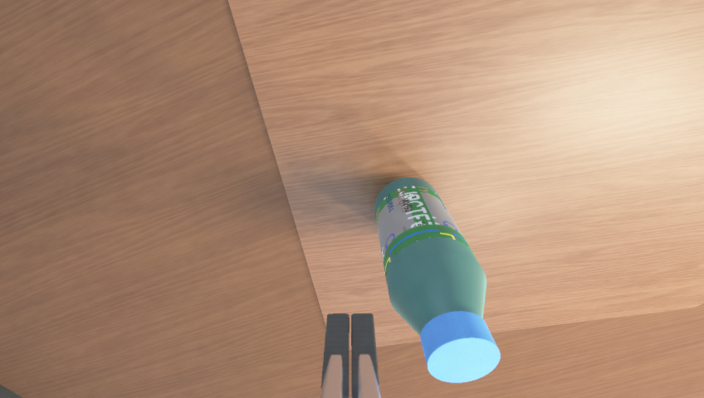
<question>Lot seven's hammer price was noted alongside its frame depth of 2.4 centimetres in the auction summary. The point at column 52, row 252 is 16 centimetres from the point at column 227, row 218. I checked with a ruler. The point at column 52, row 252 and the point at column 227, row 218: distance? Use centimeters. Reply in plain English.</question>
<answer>Measured in 3D, the distance from the point at column 52, row 252 to the point at column 227, row 218 is 16 cm.</answer>
